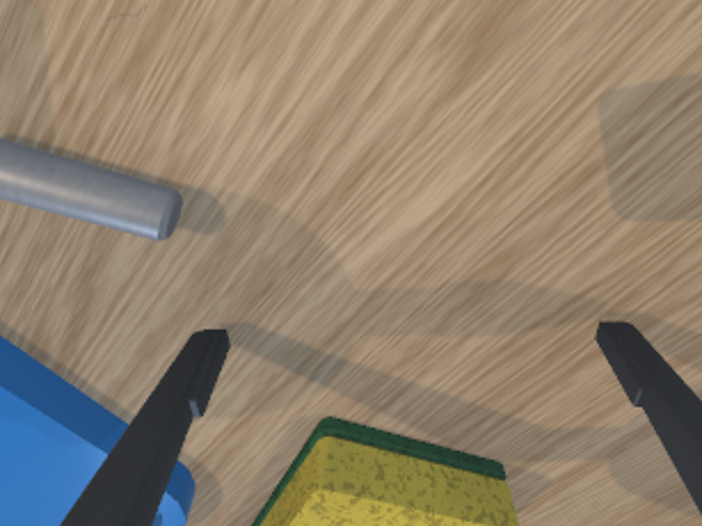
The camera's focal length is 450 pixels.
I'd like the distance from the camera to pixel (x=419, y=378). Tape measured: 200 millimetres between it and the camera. 200 millimetres.
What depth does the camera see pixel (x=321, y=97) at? Roughly 129 millimetres.
